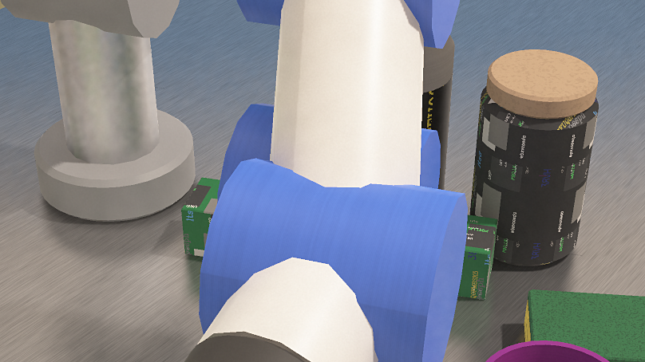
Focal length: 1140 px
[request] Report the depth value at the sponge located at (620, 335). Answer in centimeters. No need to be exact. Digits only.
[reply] 67
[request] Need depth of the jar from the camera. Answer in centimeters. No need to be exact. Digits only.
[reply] 71
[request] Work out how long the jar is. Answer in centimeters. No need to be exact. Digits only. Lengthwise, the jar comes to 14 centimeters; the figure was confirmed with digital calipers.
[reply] 14
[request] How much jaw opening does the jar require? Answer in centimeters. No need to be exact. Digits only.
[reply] 7
